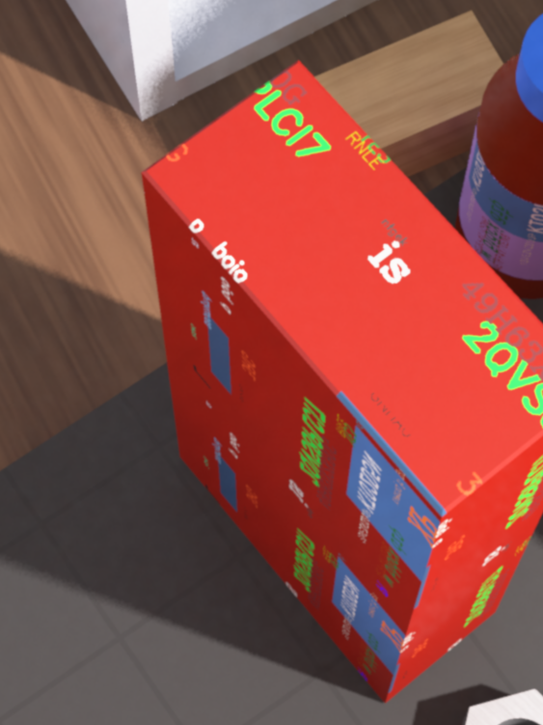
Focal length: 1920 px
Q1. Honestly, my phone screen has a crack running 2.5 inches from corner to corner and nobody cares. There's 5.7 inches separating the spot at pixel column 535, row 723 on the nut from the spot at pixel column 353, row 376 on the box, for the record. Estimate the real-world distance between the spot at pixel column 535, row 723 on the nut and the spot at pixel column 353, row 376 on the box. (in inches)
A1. 5.7 inches.

